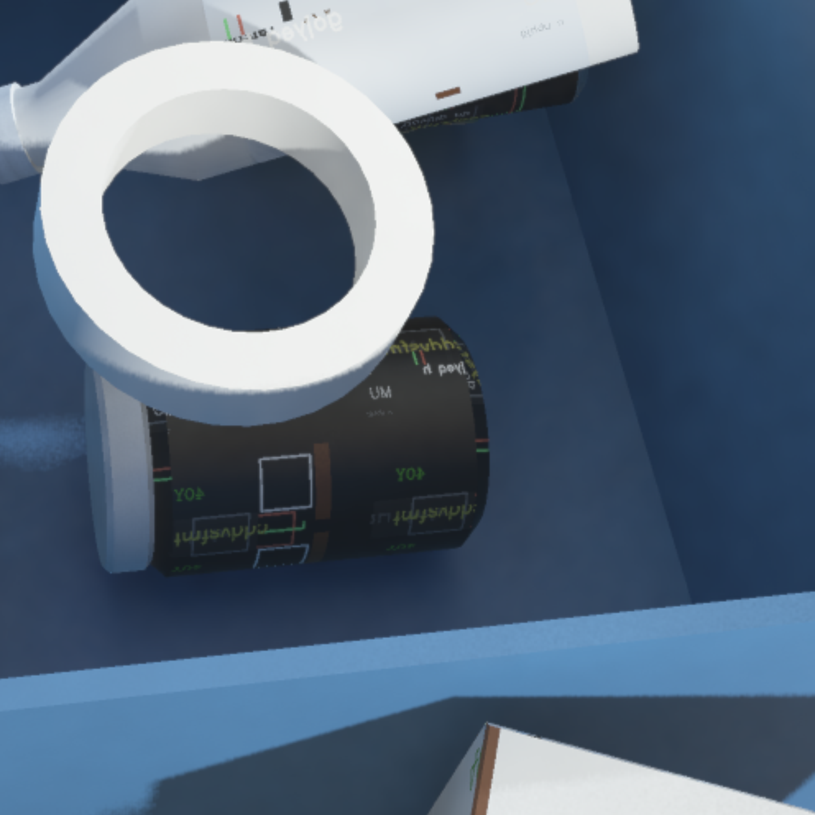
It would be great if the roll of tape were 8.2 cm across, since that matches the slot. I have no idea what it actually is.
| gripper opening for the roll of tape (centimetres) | 10.7 |
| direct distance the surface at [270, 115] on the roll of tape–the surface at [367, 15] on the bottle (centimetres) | 4.4 |
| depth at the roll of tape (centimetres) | 53.2 |
